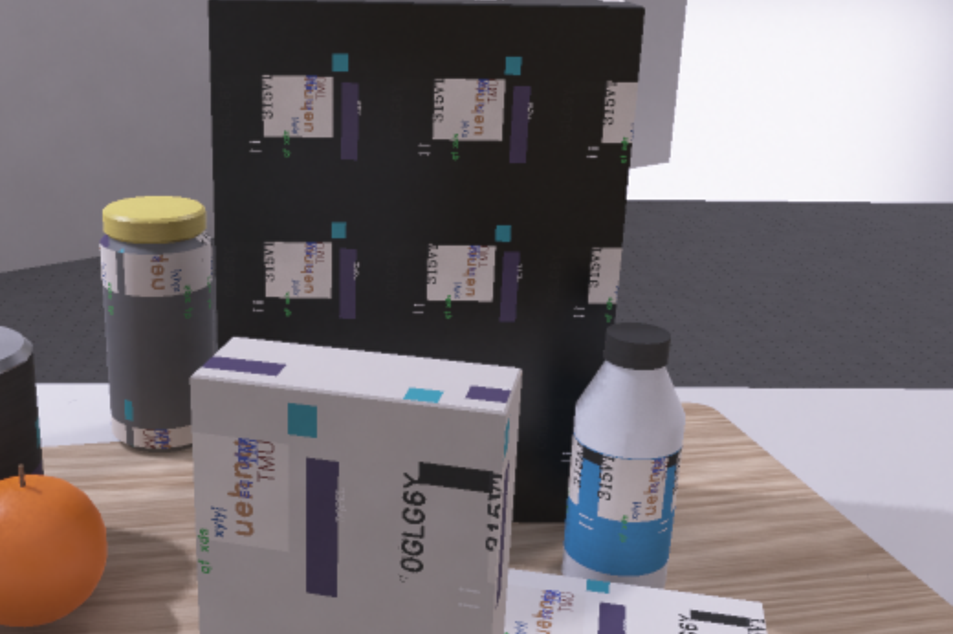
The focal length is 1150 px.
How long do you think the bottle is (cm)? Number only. 13
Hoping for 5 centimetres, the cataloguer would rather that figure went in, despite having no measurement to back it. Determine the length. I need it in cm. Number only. 13
